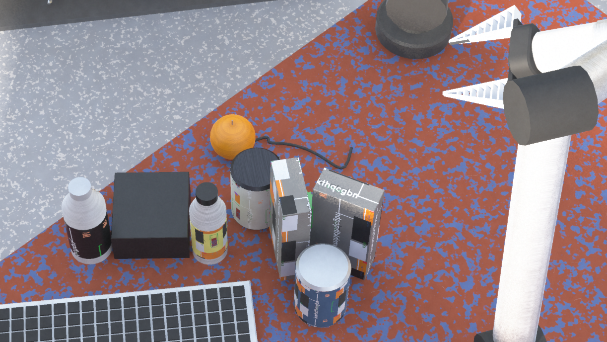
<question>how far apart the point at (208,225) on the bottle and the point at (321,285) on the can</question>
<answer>0.18 m.</answer>
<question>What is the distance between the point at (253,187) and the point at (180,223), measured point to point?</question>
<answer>0.12 m.</answer>
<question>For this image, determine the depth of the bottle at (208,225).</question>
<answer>1.73 m.</answer>
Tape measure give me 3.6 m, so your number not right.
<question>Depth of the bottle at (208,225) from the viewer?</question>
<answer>3.6 m.</answer>
